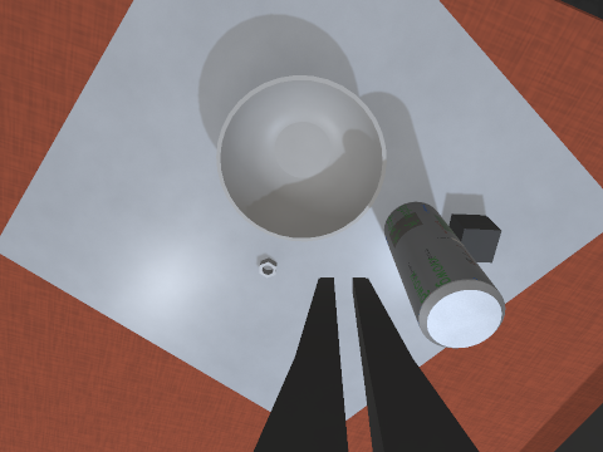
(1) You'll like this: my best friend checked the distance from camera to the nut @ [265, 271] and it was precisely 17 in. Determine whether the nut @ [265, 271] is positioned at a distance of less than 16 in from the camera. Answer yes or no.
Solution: no
